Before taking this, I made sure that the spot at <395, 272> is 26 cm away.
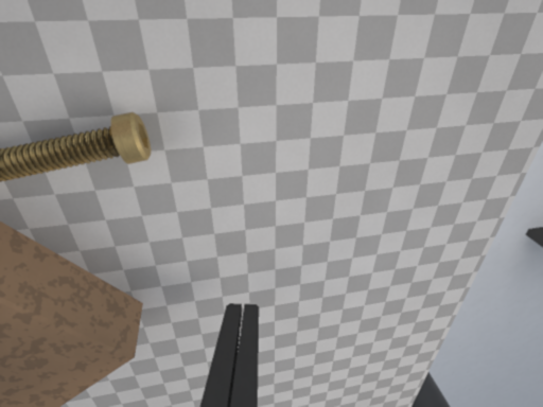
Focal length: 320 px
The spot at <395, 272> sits 26 cm from the camera.
